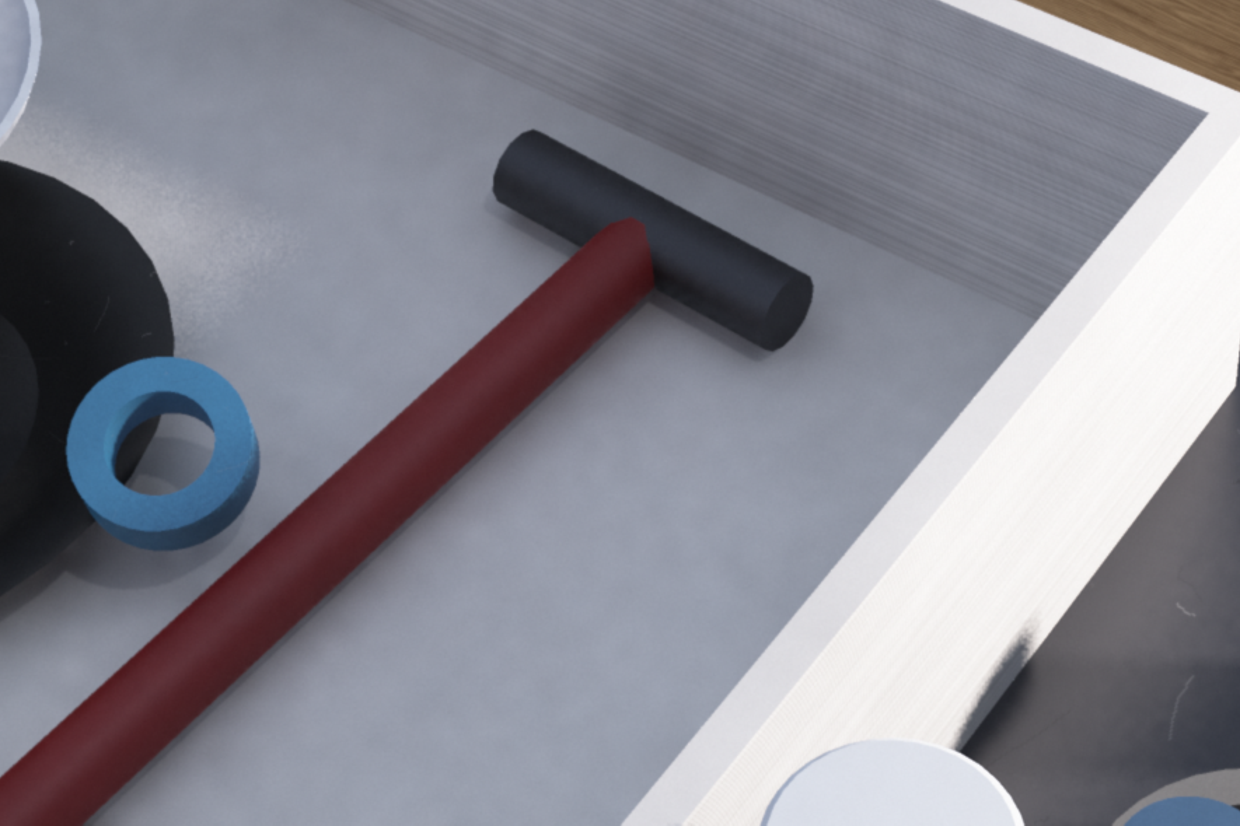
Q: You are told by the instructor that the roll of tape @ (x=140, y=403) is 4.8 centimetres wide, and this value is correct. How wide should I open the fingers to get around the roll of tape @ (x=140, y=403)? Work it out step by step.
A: Physical size = 4.8 cm, as given
There's nothing to calculate: the width is 4.8 cm.
